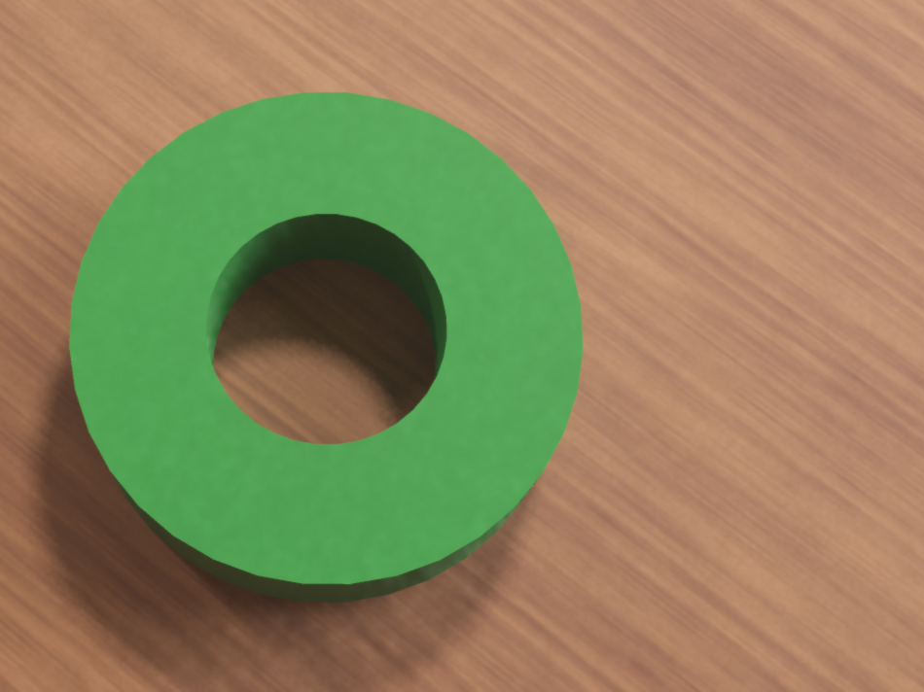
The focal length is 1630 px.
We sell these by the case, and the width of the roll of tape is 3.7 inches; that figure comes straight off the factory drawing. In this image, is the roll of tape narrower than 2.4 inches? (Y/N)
N
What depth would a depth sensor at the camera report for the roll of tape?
12 inches
